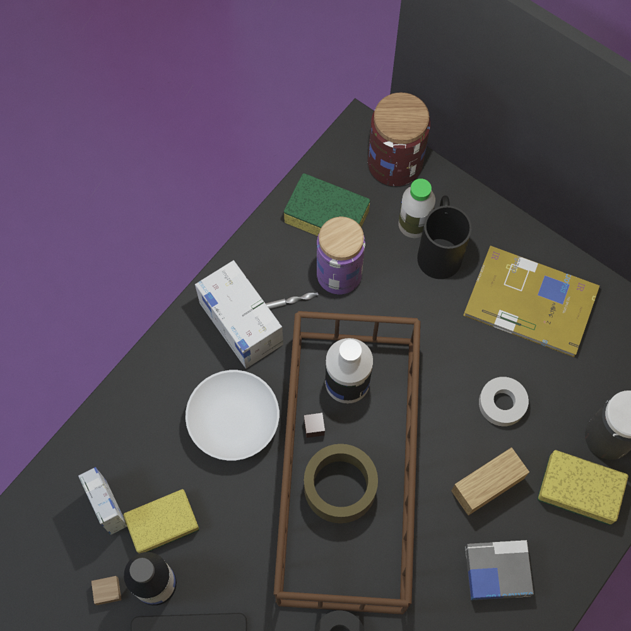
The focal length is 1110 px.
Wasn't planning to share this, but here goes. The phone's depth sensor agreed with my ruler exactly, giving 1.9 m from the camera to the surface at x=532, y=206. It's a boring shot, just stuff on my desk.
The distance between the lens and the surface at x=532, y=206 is 1.9 m.
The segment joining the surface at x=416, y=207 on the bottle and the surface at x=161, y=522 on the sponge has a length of 0.56 m.
